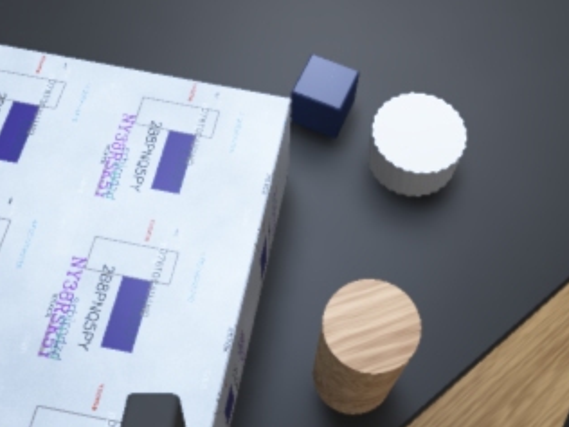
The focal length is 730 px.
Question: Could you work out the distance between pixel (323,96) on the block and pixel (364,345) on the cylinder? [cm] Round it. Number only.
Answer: 16

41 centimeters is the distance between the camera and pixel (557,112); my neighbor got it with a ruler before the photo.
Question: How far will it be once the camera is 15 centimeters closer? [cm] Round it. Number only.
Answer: 26

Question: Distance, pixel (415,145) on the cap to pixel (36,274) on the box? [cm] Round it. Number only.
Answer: 19

